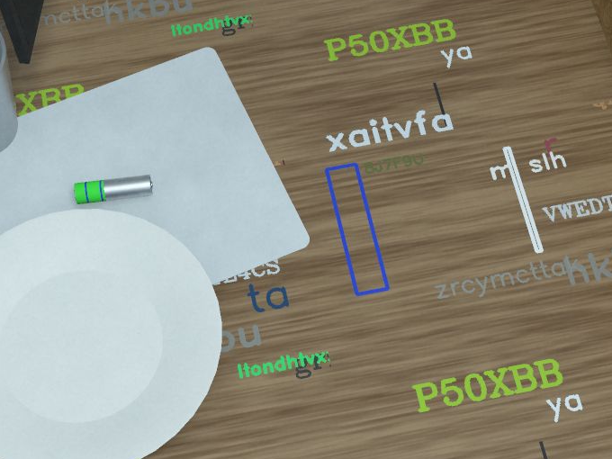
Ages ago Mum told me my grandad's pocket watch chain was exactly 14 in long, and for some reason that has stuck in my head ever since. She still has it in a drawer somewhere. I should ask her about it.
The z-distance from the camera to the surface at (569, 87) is 45 in.
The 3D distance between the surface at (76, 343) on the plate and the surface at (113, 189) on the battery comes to 5 in.
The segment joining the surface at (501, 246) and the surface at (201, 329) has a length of 10 in.
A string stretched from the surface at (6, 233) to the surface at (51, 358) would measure 5 in.
